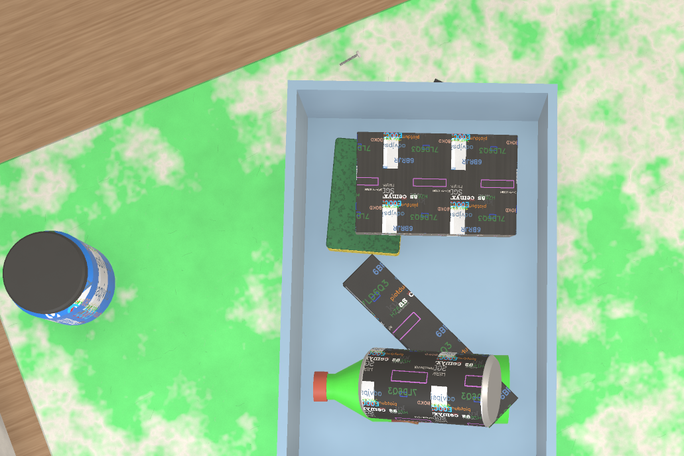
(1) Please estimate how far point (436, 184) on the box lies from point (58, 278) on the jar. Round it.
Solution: 15 inches
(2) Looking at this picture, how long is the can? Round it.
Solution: 5 inches
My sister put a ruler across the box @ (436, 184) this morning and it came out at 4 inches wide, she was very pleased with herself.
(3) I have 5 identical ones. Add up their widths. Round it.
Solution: 20 inches
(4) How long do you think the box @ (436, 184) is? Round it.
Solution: 6 inches
